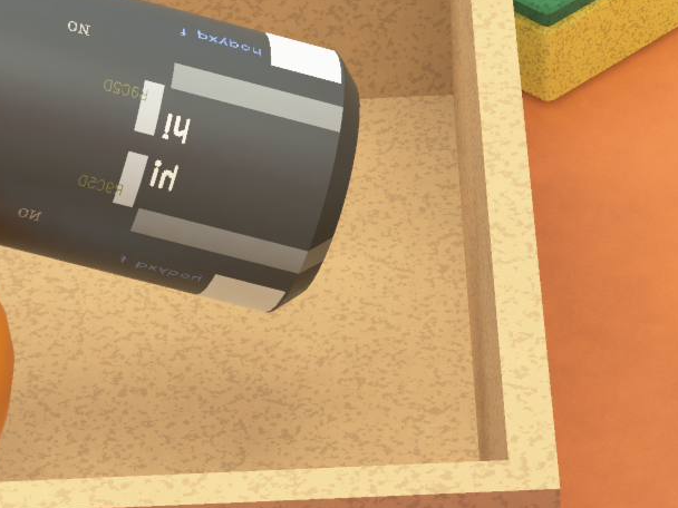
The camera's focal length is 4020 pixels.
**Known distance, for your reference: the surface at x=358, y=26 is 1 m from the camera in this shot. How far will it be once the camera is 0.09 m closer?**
0.91 m

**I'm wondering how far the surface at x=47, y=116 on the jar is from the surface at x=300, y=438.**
0.133 m

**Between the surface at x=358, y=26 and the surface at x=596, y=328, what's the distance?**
0.113 m

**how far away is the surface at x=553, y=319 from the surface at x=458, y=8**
0.085 m

